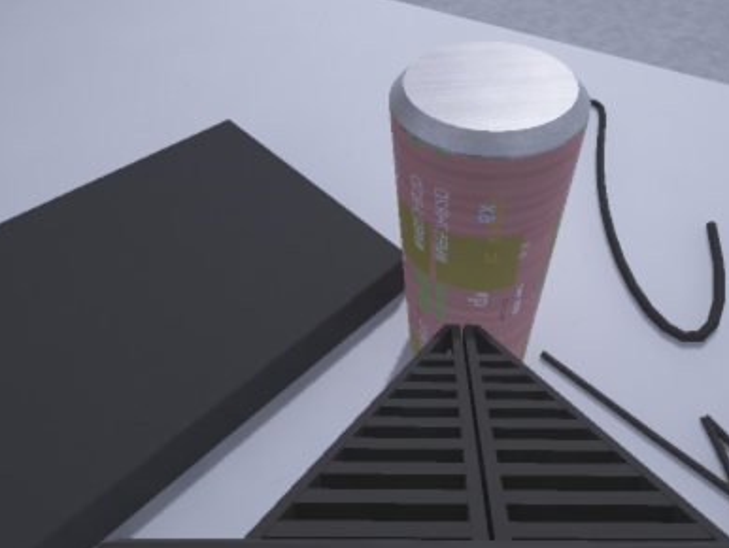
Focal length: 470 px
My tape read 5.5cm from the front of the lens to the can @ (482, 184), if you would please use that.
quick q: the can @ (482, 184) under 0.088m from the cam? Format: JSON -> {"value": true}
